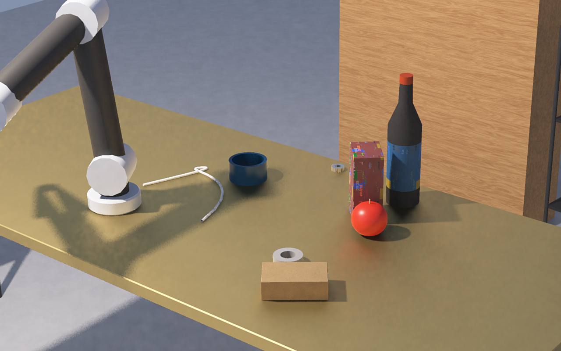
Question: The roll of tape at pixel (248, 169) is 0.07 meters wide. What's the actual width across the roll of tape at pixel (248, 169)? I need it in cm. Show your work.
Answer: True size = 7.0 cm (as stated)
So the width is 7.0 cm.
